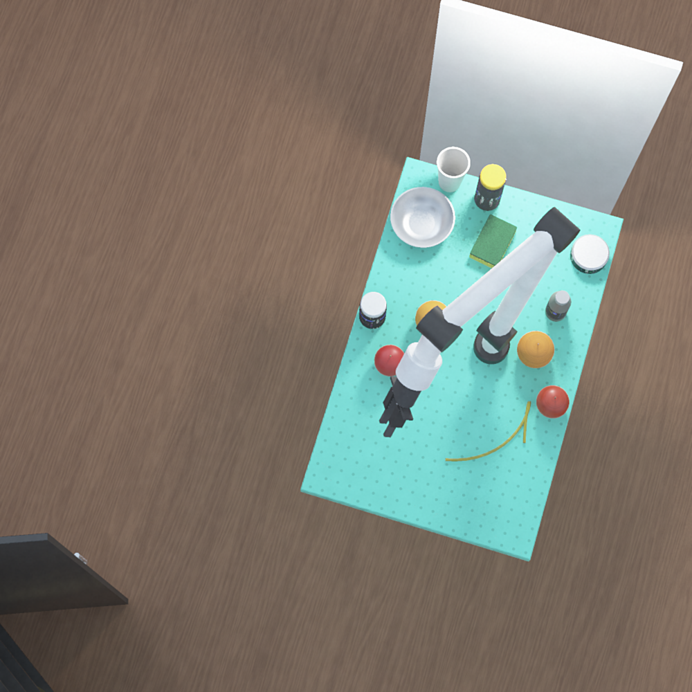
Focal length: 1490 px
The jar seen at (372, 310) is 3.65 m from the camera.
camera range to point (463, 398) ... 3.7 m.
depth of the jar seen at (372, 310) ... 3.65 m.
